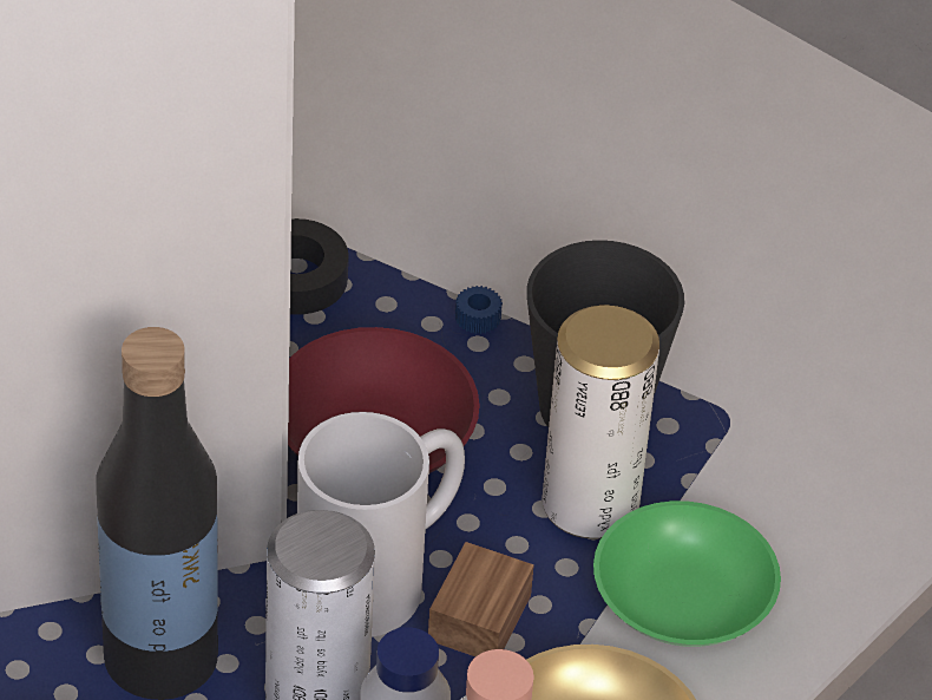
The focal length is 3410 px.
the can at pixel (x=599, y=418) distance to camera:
1.77 m
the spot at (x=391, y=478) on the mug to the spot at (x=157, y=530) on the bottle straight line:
0.17 m
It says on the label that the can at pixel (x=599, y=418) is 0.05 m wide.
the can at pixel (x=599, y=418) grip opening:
0.05 m
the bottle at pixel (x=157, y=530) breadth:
0.06 m
